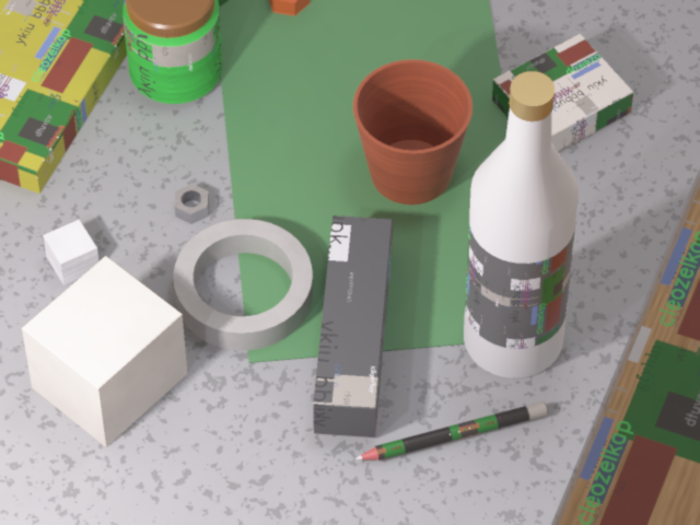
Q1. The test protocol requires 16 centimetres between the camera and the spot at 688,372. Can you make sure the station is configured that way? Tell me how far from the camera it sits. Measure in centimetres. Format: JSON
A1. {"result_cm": 324}

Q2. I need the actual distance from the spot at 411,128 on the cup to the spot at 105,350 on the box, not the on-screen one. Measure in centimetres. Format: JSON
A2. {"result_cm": 34}

